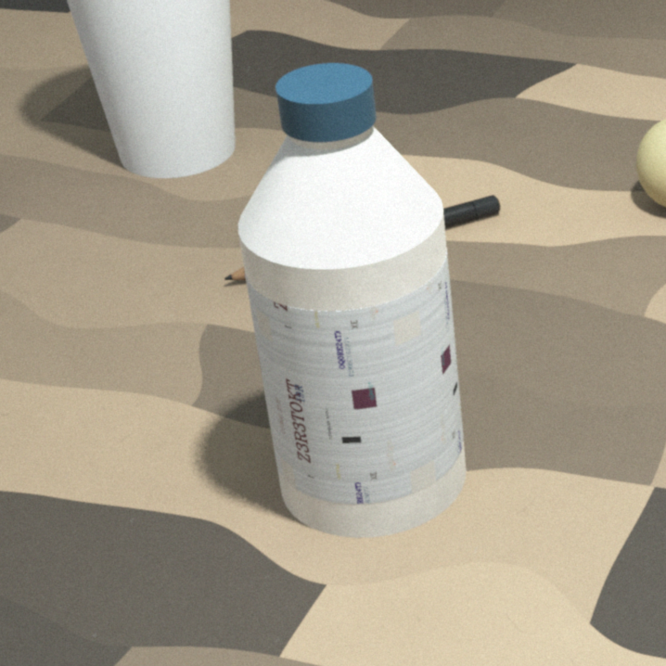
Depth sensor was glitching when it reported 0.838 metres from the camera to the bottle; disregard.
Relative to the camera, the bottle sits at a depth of 0.531 metres.
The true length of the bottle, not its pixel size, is 0.163 metres.
